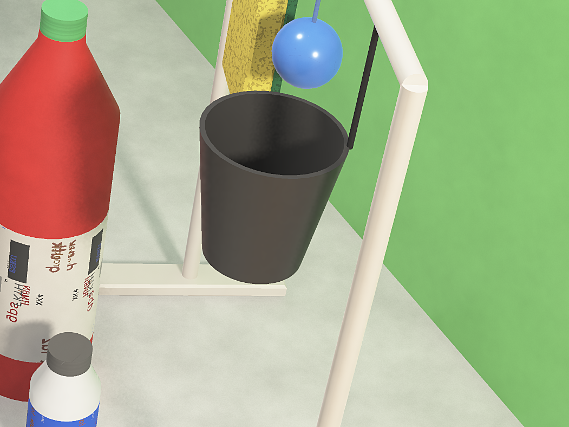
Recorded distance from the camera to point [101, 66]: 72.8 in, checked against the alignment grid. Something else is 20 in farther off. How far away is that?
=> That comes to 92.8 in.
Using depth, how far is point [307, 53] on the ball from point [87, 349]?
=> 12.6 in
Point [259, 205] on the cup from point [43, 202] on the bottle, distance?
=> 12.5 in
